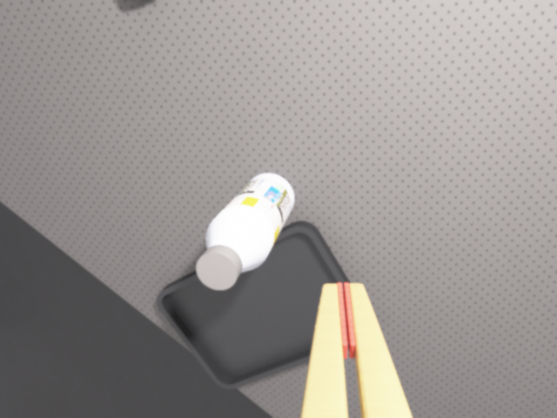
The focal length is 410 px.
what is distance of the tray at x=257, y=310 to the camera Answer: 48.6 centimetres
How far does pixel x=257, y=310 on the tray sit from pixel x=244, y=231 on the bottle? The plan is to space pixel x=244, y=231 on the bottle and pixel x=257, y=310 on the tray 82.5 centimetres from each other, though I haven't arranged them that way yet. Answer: 20 centimetres
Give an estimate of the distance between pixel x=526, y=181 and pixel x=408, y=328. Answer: 20.1 centimetres
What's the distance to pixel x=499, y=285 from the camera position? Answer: 41.2 centimetres
